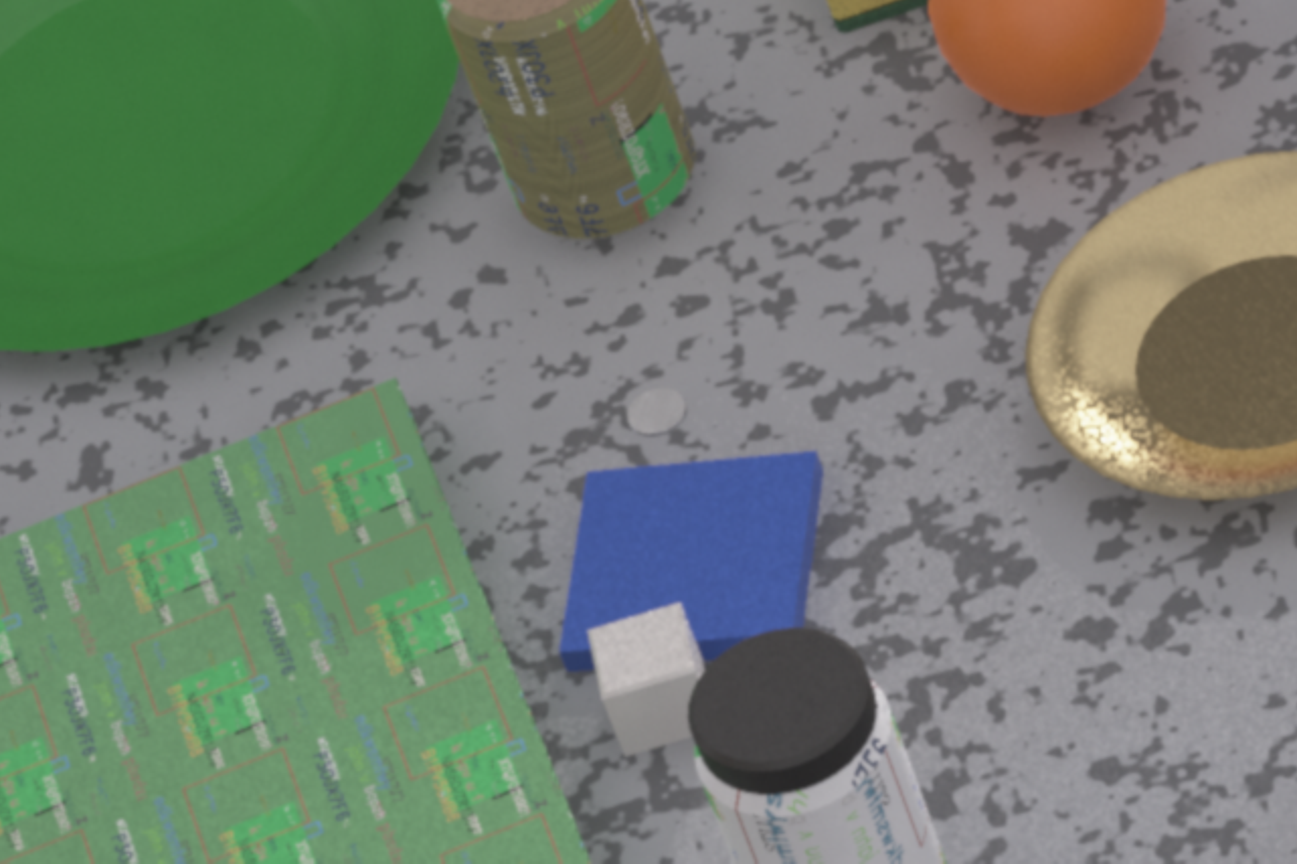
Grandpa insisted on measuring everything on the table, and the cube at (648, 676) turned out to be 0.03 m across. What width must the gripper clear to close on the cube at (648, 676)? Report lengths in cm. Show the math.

Real size = 3.0 cm (from the question)
So the width is 3.0 cm.
